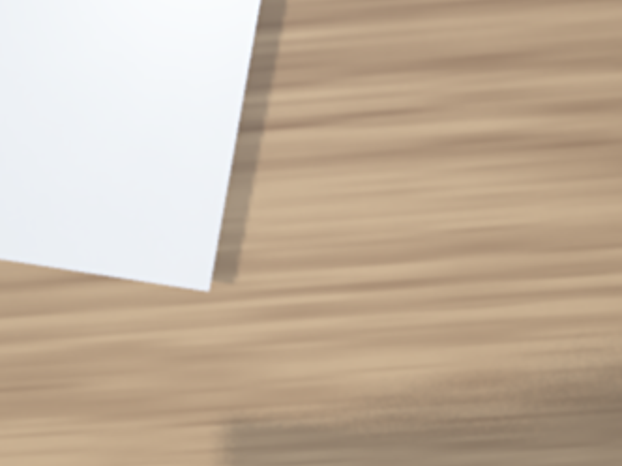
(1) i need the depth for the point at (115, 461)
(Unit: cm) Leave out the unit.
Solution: 12.7
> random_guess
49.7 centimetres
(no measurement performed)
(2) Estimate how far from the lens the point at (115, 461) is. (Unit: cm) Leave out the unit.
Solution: 12.7
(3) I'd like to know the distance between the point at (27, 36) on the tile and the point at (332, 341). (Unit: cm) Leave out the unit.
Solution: 5.2
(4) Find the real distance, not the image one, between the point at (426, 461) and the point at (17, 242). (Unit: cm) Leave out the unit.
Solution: 6
